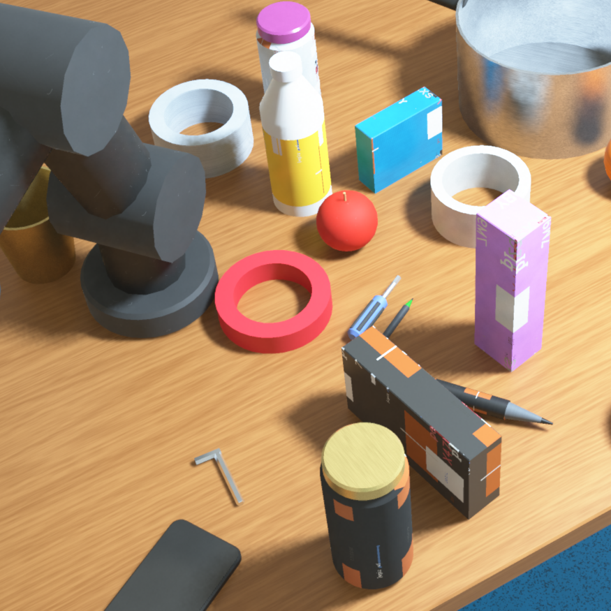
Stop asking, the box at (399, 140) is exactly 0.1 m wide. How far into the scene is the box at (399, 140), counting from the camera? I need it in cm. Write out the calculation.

Actual span = 10.0 cm (from the question)
Edges: (358, 163), (441, 114)
Span in pixels = √((441 - 358)² + (163 - 114)²) = 96 px
Focal length ≈ 1290 px
Distance = focal length × actual span / span in pixels = 1290 × 10.0 / 96 = 134.4 cm
